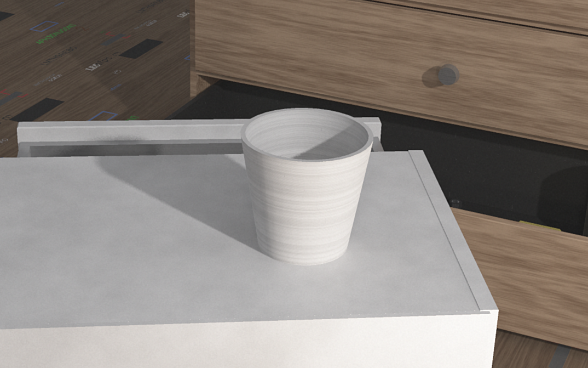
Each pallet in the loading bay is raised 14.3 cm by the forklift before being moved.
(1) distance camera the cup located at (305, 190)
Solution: 72.1 cm
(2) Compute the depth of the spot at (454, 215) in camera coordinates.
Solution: 141.8 cm
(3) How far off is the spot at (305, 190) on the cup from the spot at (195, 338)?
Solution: 10.7 cm
